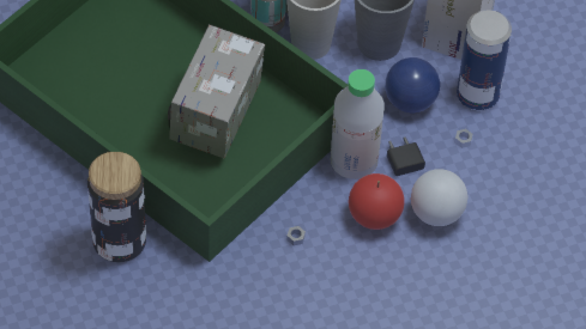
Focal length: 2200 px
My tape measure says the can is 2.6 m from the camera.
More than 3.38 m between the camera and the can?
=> Nope.
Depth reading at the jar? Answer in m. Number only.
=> 2.46
